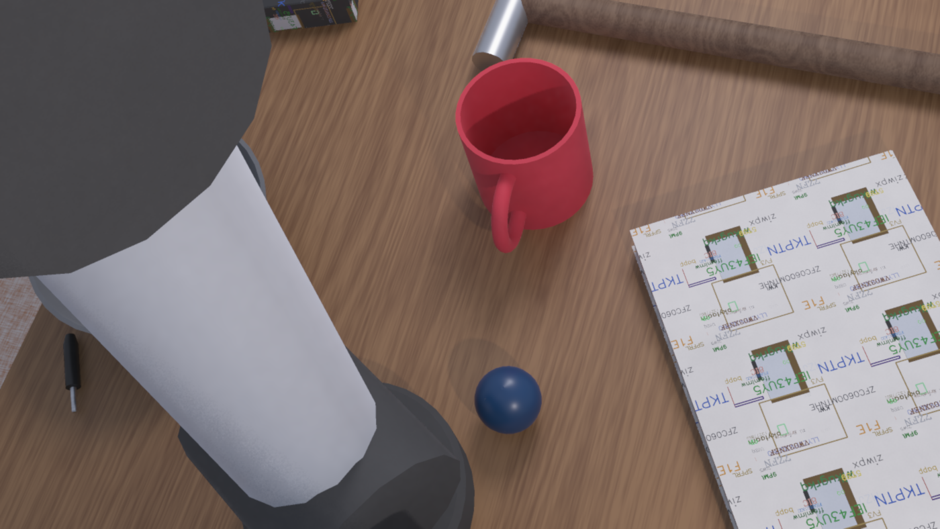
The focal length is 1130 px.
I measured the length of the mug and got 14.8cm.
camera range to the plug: 100.5cm
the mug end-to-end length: 14.8cm
